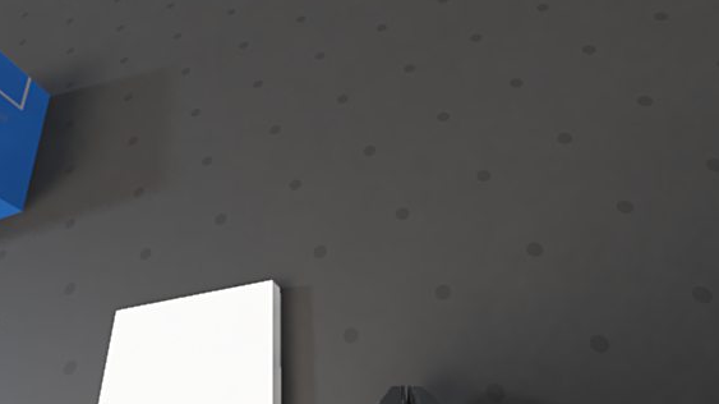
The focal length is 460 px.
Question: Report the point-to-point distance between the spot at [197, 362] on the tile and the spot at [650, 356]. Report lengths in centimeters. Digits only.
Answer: 14

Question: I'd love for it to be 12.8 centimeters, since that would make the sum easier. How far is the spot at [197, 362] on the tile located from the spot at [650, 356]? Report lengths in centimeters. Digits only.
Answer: 14

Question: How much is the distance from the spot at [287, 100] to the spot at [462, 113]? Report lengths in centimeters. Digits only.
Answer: 8.3

